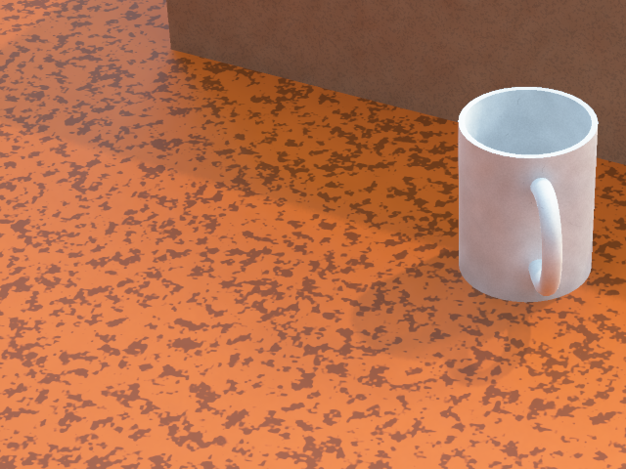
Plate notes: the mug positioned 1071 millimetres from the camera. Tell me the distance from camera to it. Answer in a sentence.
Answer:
The camera is 1071 millimetres from the mug.
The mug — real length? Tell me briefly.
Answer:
124 millimetres.
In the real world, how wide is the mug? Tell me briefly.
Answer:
76 millimetres
